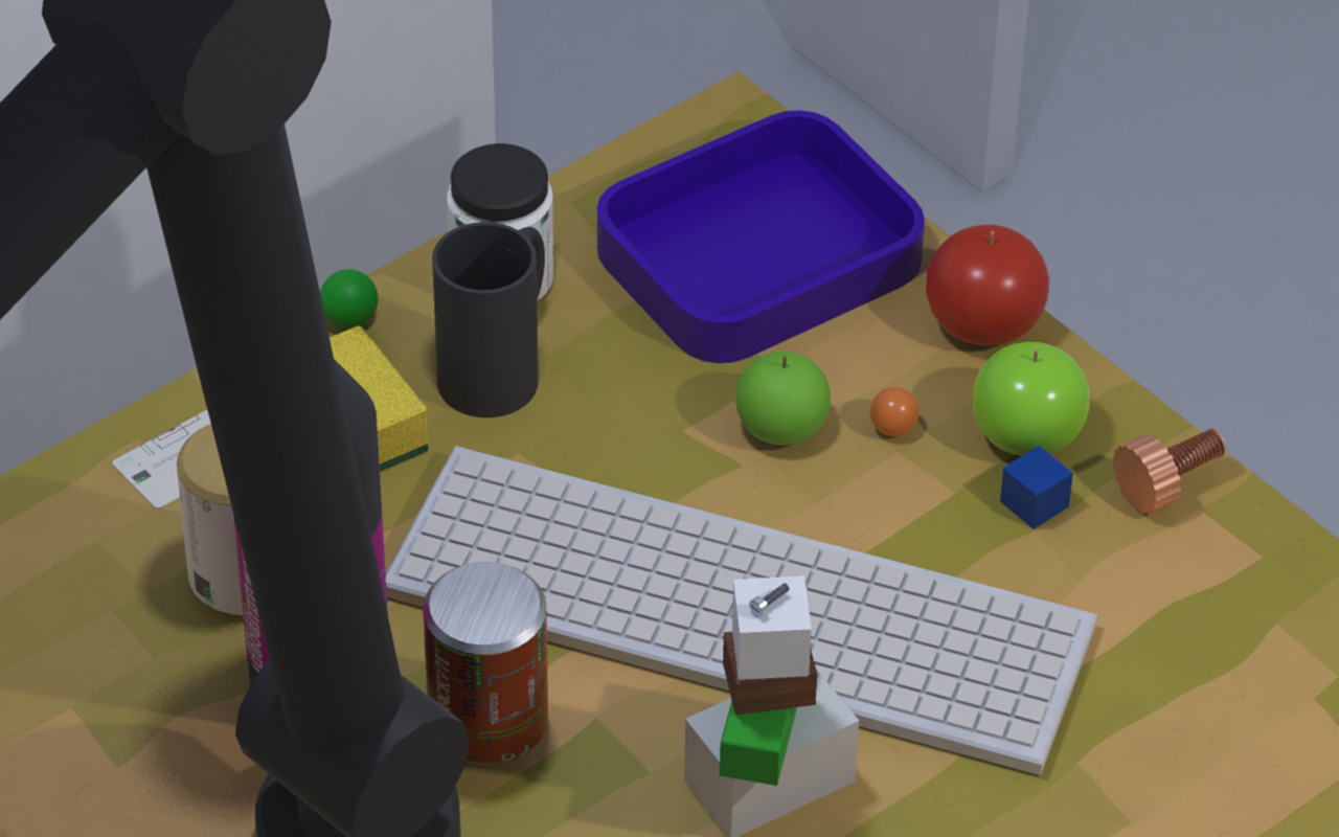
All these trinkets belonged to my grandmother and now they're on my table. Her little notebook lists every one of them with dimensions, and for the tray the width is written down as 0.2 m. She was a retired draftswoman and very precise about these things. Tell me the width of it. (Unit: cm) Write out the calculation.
Real size ≈ 20.0 cm (from the question)
So the width is 20.0 cm.
